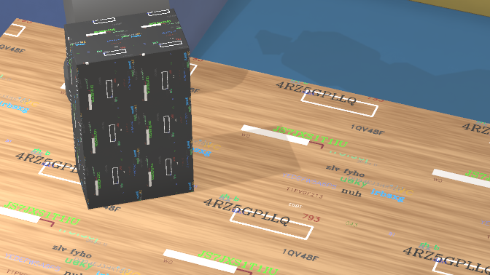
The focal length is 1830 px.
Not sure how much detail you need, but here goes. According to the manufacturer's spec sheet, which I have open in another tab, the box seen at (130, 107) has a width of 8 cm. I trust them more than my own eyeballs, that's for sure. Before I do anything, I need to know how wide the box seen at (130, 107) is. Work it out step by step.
Real span = 8.0 cm (from the question)
So the width is 8.0 cm.
